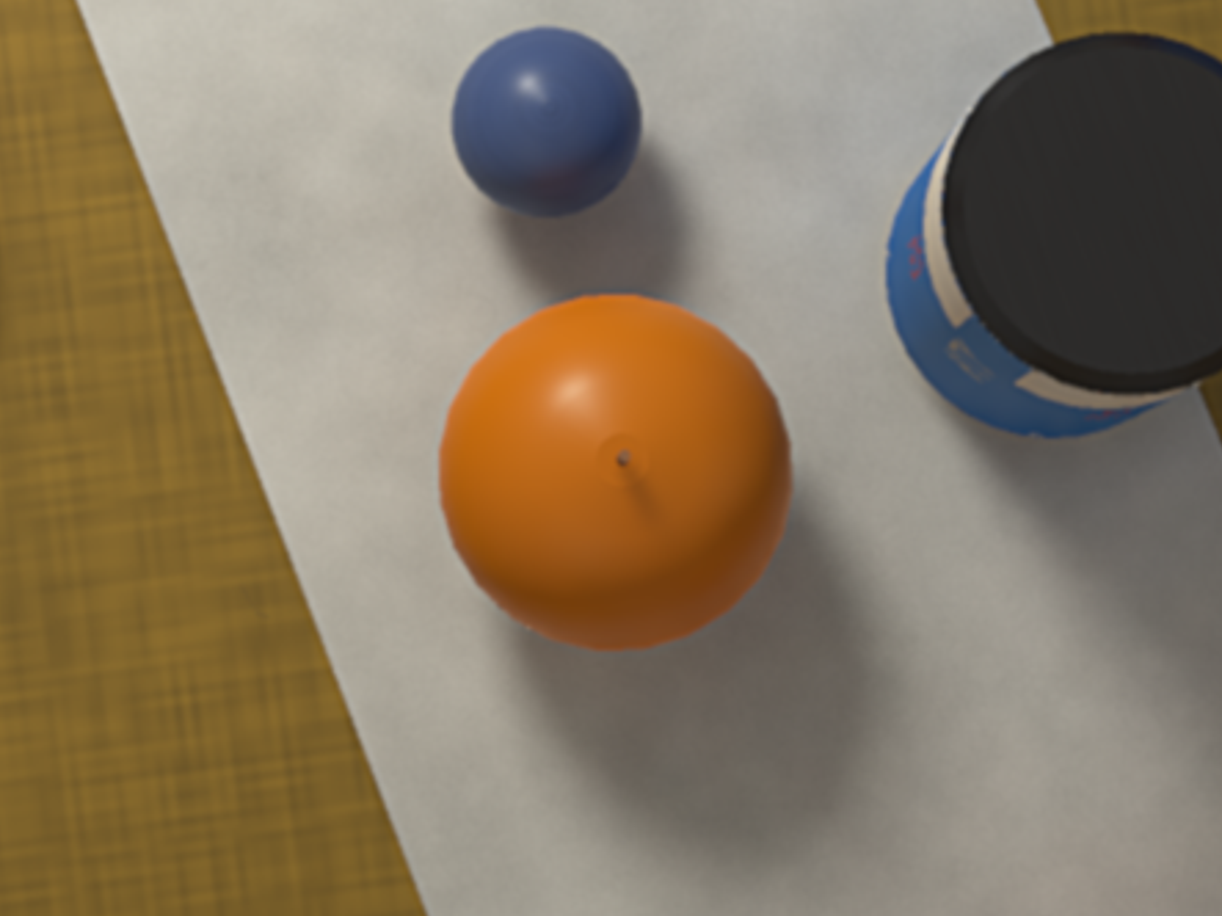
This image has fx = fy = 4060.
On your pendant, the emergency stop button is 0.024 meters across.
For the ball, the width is 0.041 meters.
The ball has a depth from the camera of 0.885 meters.
